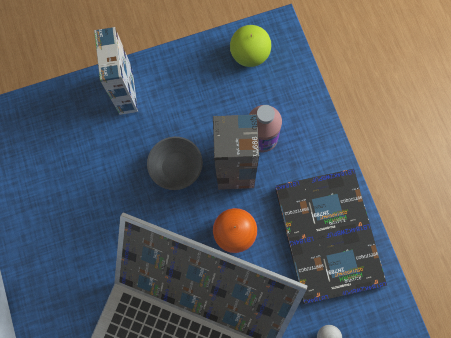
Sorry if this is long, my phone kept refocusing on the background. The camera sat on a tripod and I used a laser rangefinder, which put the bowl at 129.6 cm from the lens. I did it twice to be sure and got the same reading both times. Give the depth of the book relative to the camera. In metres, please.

The camera is 1.227 m from the book.

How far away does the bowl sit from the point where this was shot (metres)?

1.296 m from the camera.

